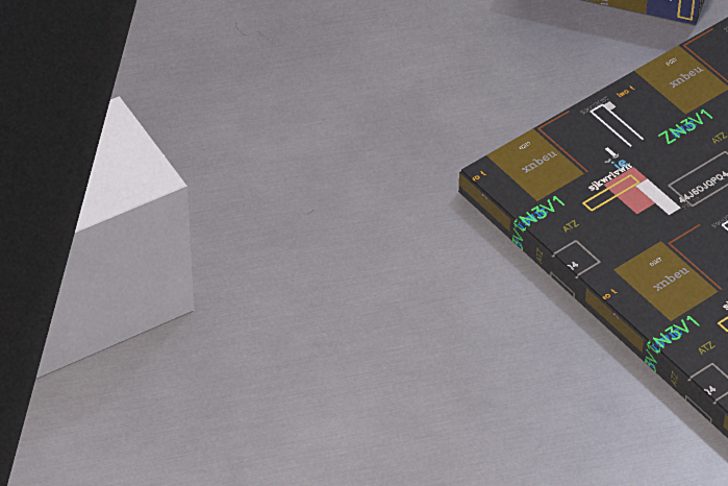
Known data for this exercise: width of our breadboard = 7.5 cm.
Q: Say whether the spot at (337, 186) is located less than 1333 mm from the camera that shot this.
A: Yes.
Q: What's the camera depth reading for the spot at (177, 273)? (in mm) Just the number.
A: 1091
